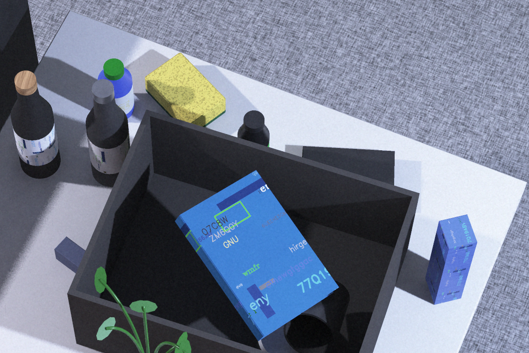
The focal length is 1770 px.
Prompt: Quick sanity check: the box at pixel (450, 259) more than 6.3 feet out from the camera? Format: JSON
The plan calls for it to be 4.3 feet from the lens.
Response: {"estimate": true}

